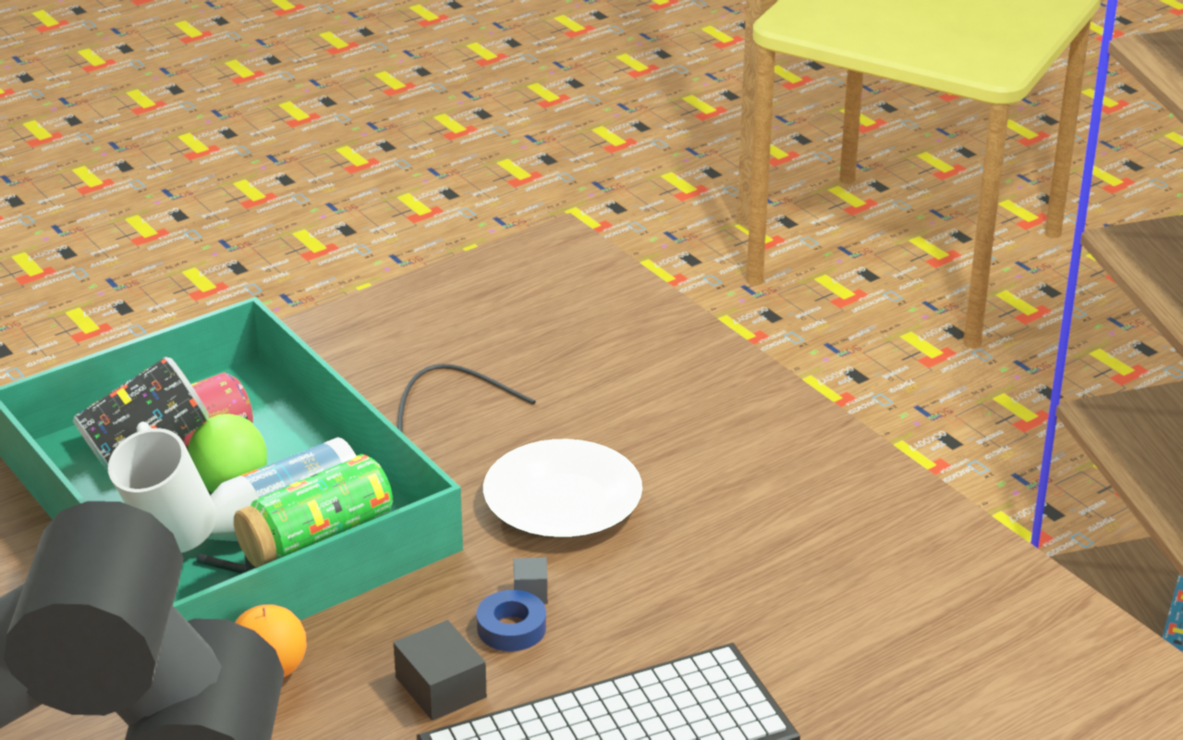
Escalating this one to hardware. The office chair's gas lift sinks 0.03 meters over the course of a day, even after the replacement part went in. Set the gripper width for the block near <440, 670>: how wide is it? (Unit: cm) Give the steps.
Depth ≈ 199.9 cm
Endpoints: (403, 685), (477, 653)
Apparent size = √((477 - 403)² + (685 - 653)²) = 81 px
Focal length ≈ 2290 px
Physical size = depth · apparent size / focal length = 199.9 · 81 / 2290 = 7.1 cm
